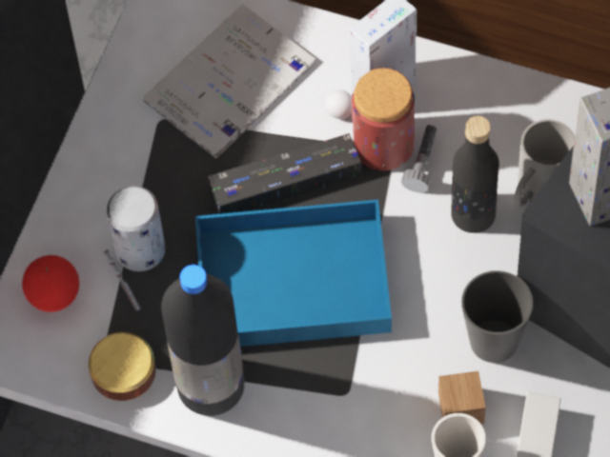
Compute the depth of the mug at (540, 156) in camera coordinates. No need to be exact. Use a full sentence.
The range from the camera to the mug at (540, 156) is 3.4 m.

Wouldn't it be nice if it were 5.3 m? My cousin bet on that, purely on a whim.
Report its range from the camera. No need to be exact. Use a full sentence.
Relative to the camera, the mug at (540, 156) sits at a depth of 3.4 m.

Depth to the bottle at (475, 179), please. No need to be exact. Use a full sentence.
Measured from the camera, the bottle at (475, 179) is 3.2 m away.

